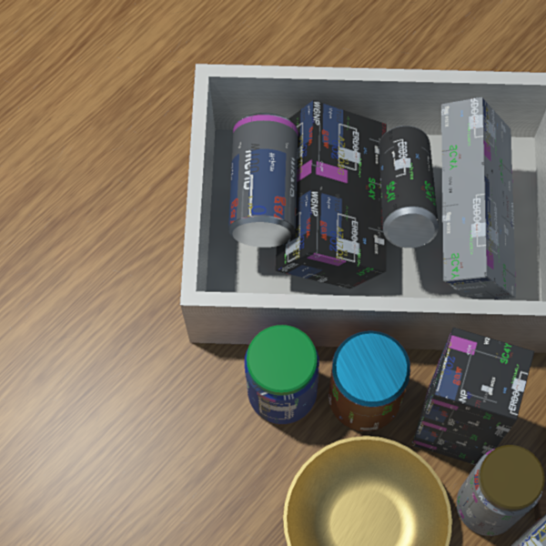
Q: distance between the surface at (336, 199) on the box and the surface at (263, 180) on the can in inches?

About 3.2 inches apart.

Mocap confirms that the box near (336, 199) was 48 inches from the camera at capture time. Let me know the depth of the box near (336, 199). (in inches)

The depth is 48 inches.

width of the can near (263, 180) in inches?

2.5 inches

